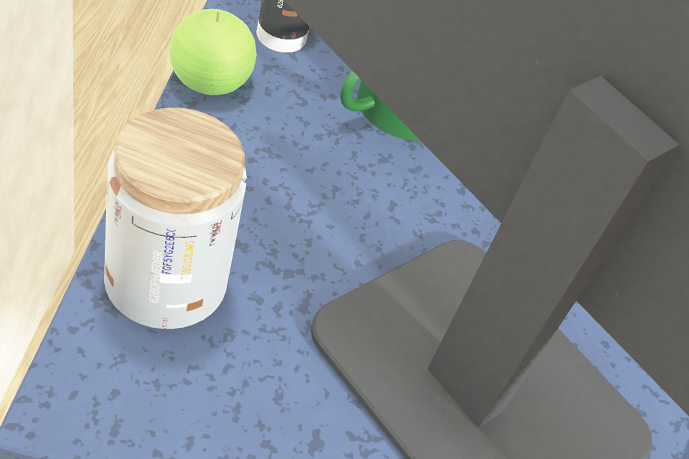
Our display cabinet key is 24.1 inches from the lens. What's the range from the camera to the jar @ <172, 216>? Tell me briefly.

Somewhere near 23.4 inches.

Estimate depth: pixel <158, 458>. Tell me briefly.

That's 24.7 inches.

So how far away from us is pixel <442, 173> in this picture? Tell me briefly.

Approximately 33.2 inches.

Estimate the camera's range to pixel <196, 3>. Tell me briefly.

Roughly 84.5 inches from the viewpoint.

